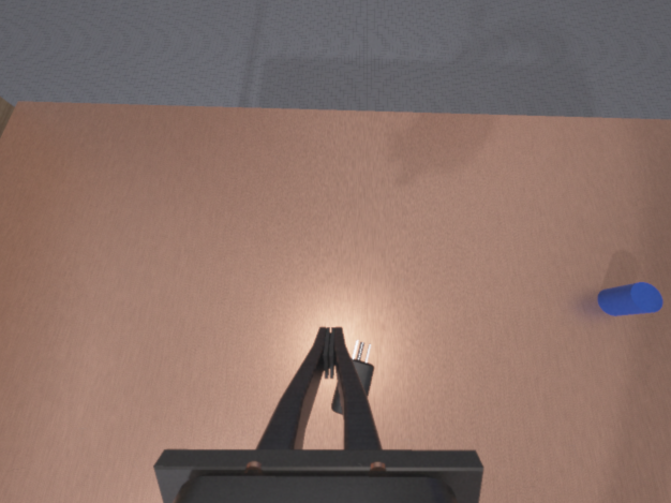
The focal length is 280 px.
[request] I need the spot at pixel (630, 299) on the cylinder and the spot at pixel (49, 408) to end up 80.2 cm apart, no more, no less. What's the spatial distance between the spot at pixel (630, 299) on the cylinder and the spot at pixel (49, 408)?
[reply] 58.4 cm.
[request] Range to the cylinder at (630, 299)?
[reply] 27.7 cm.
